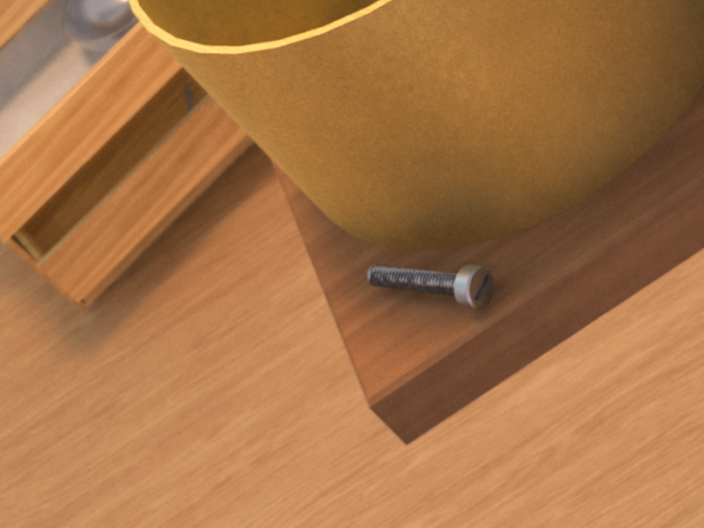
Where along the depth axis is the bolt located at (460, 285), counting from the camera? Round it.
62 centimeters
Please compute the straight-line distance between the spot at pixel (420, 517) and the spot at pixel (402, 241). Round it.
125 centimeters
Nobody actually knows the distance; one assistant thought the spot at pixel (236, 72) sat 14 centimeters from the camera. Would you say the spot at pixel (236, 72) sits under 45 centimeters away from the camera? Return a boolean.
false
